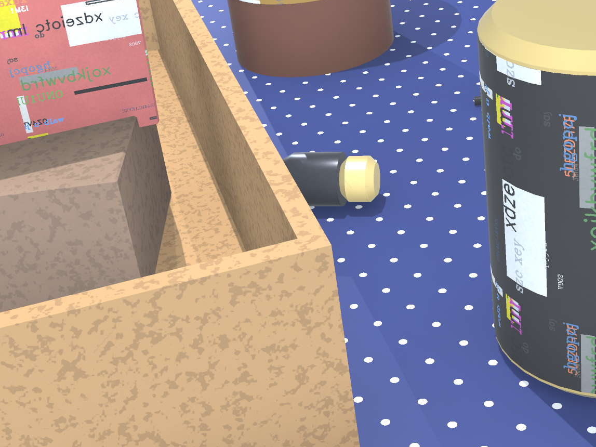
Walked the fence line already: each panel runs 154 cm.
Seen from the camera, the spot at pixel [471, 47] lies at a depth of 57 cm.
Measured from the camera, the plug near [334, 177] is 43 cm away.
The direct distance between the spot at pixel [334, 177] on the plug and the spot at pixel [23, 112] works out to 12 cm.
